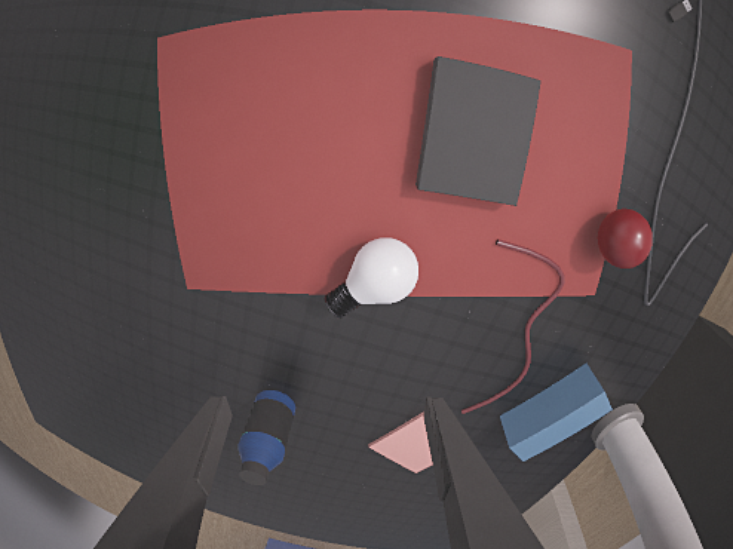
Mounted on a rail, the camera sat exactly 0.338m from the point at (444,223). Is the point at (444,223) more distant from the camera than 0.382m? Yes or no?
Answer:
no
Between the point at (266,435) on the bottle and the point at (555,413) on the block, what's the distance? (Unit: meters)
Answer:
0.357m
